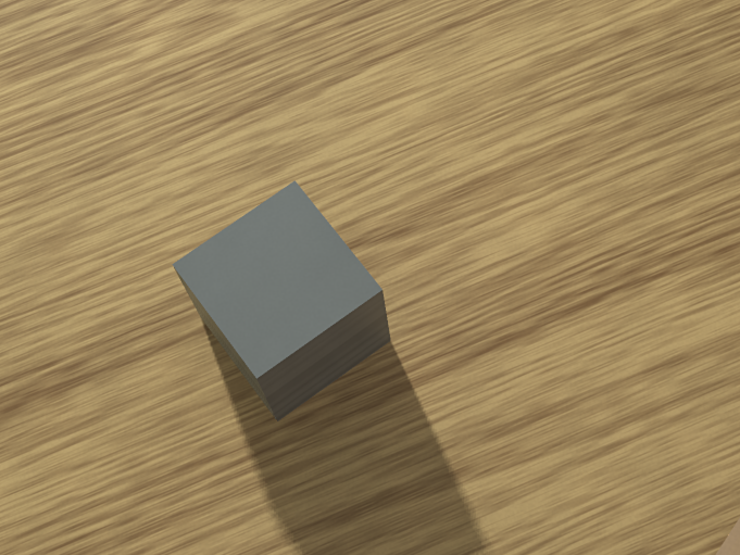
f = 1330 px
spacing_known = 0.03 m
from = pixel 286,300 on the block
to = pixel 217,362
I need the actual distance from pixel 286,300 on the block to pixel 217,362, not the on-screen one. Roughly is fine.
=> 0.03 m
